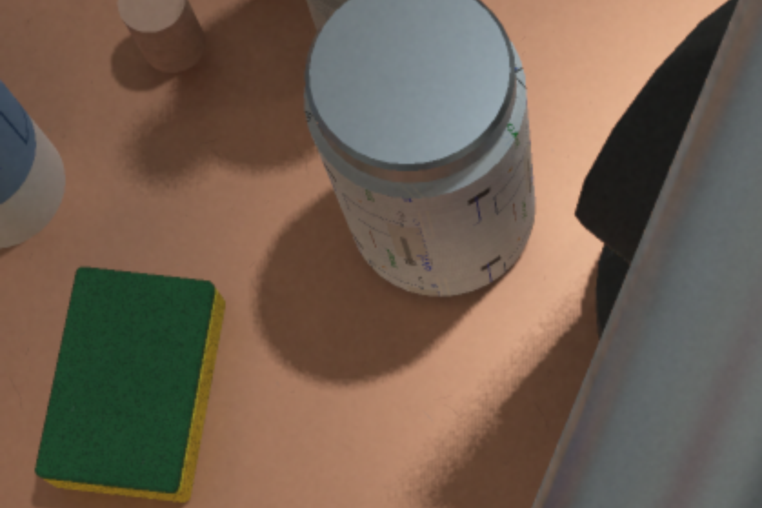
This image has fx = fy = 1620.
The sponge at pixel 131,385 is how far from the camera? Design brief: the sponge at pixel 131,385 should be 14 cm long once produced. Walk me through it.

True size: about 9.3 cm
Opposite edges: (111, 493), (150, 274)
Size in pixels = sqrt((150 - 111)^2 + (493 - 274)^2) = 222 px
Distance = focal length * true size / size in pixels = 1620 * 9.3 / 222 = 67.9 cm
